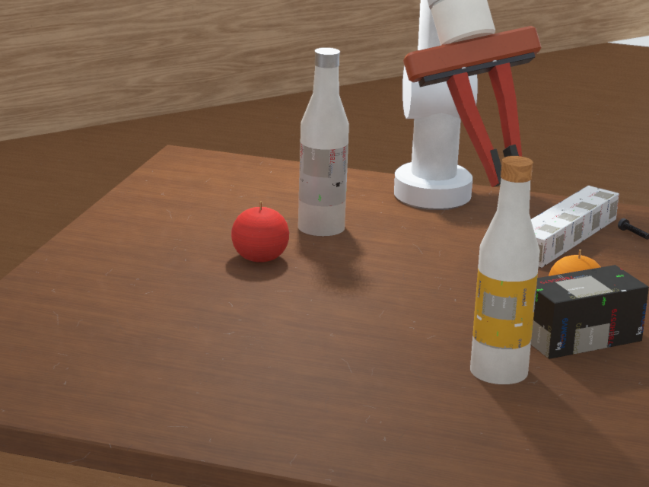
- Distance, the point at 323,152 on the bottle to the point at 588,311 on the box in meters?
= 0.42
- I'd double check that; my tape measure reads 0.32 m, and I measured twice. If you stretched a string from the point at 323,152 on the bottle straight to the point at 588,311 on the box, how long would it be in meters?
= 0.32
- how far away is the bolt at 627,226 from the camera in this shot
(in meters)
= 1.44
